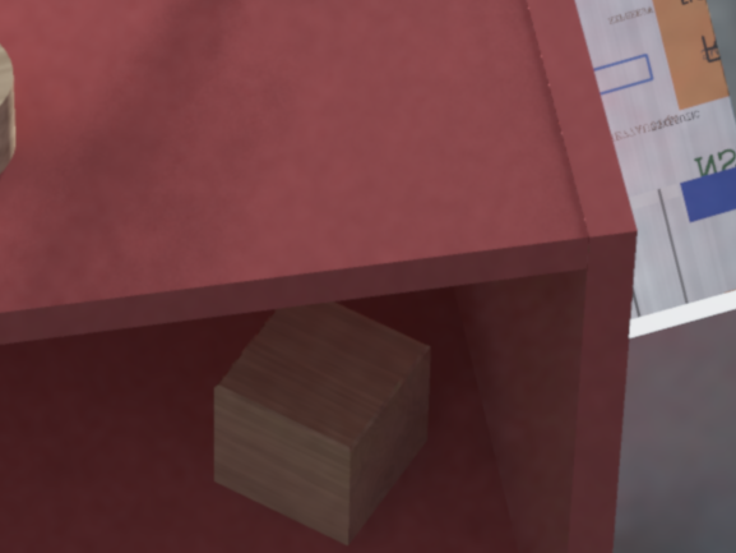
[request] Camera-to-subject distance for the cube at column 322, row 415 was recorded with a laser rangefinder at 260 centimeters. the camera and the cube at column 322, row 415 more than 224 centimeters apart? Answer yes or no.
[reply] yes
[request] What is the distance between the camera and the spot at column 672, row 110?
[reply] 334 centimeters
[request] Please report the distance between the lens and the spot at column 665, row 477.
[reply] 321 centimeters
